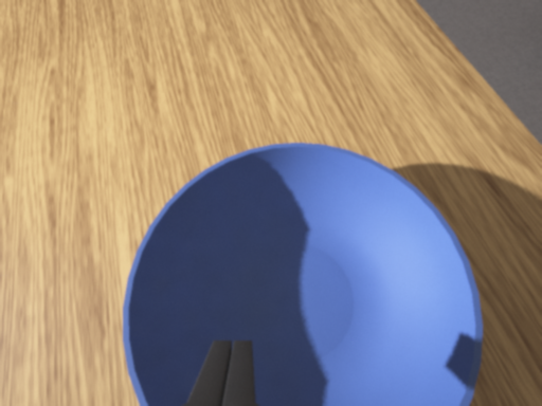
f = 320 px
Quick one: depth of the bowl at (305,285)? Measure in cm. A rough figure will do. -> About 20 centimetres from the camera.
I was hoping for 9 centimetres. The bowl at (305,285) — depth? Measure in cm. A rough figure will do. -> Close to 20 centimetres.
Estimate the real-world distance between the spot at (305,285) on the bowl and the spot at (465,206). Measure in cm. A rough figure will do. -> Close to 12 centimetres.
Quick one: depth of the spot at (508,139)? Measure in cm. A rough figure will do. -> Estimated at 23 centimetres.
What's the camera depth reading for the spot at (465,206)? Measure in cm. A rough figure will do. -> That's 21 centimetres.
